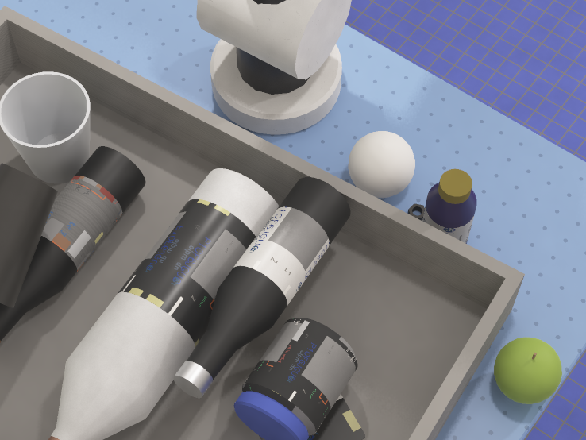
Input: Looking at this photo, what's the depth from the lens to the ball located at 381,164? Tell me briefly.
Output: Roughly 117.3 centimetres from the viewpoint.
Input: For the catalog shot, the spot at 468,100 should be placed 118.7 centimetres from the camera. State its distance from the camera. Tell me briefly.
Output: The depth is 128.6 centimetres.
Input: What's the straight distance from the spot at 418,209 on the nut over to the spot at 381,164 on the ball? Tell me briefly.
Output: About 7.3 centimetres apart.
